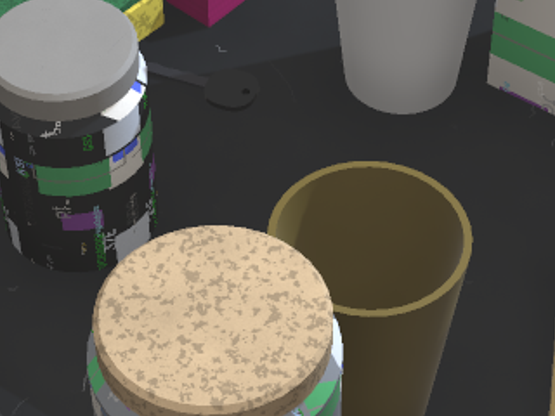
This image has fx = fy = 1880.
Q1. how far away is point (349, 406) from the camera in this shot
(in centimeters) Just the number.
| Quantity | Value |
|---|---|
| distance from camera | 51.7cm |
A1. 51.7

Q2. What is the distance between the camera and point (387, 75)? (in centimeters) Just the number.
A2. 61.2

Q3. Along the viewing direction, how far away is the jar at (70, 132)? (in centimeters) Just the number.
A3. 53.3

